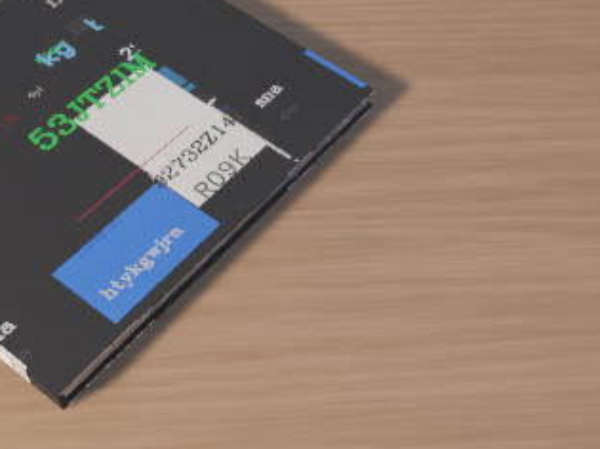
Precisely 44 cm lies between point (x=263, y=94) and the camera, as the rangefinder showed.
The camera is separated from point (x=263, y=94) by 44 cm.
